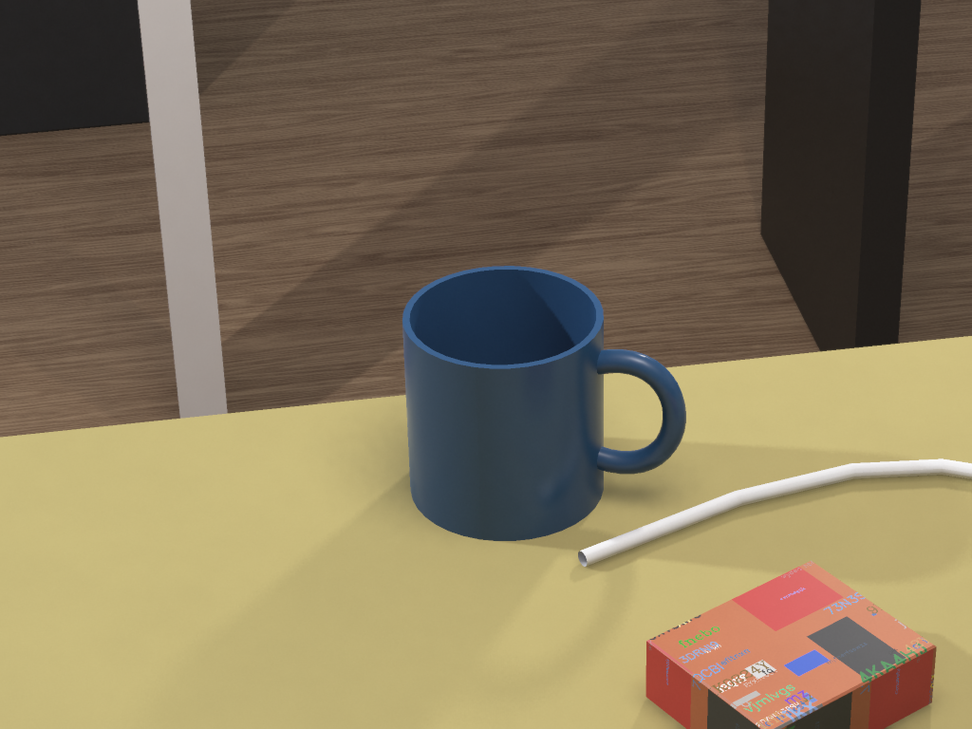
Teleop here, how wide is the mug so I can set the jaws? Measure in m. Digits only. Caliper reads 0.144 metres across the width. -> 0.144
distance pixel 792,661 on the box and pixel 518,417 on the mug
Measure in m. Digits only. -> 0.201
